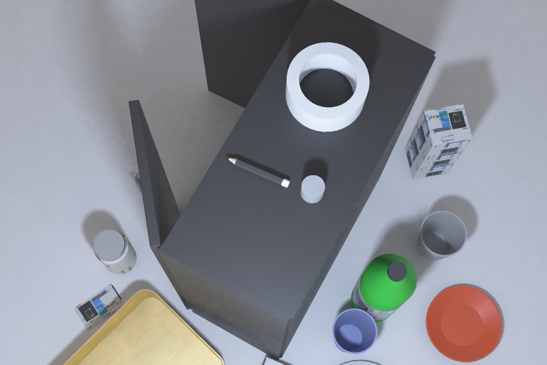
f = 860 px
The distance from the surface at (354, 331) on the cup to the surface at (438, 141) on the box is 1.3 ft.
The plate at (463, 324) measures 0.5 ft across.
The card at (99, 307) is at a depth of 5.4 ft.
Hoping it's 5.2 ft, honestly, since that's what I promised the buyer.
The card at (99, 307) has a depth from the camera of 5.4 ft.
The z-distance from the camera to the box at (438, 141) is 5 ft.
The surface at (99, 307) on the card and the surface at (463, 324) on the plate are 2.3 ft apart.
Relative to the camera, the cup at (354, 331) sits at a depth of 5.4 ft.
